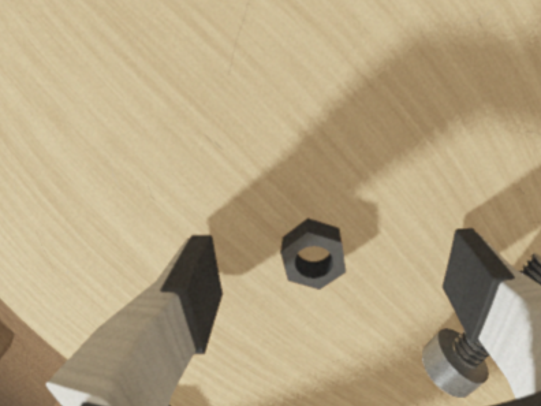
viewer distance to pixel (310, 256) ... 11.1 centimeters
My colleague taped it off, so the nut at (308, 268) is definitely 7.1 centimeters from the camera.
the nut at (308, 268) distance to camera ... 7.1 centimeters
